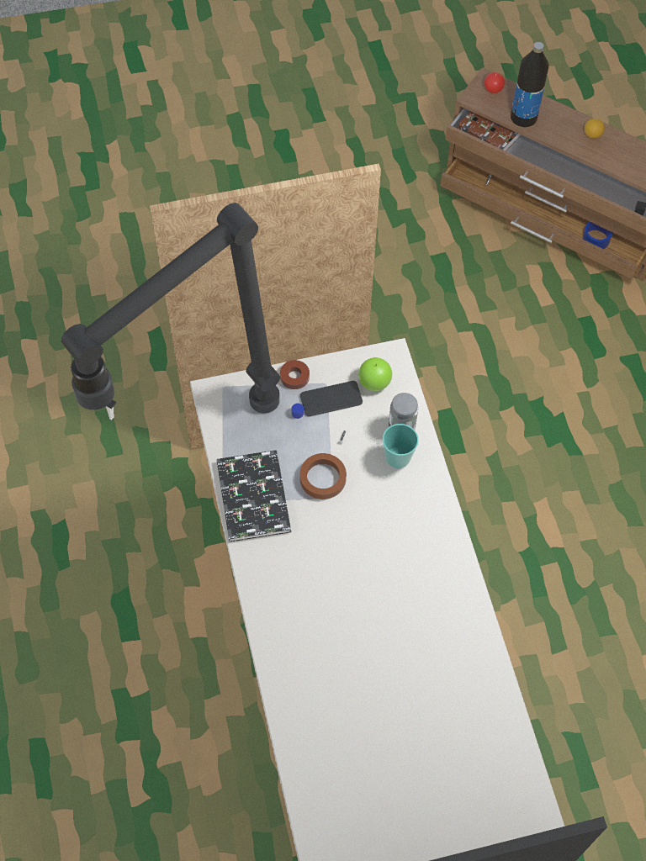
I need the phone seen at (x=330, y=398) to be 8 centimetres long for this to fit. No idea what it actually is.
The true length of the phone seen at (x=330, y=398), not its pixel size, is 14 centimetres.
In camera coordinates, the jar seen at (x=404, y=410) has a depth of 294 centimetres.
